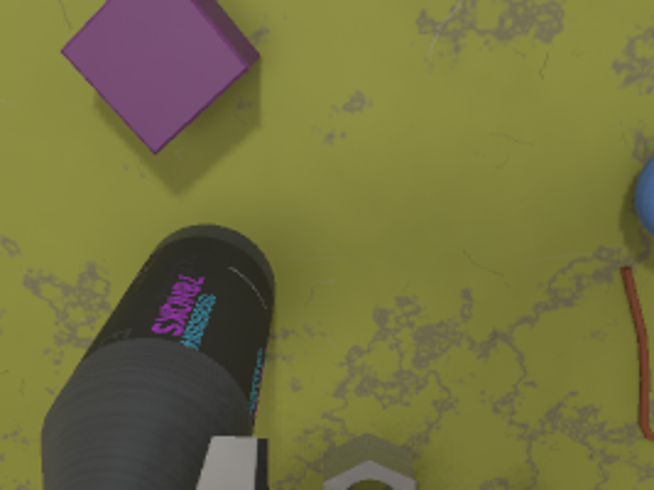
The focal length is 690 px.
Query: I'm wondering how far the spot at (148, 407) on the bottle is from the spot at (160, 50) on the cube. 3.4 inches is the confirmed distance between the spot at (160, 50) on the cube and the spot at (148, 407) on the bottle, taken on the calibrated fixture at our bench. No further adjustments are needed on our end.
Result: 3.4 inches.
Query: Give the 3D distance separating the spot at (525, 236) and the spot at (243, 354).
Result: 4 inches.
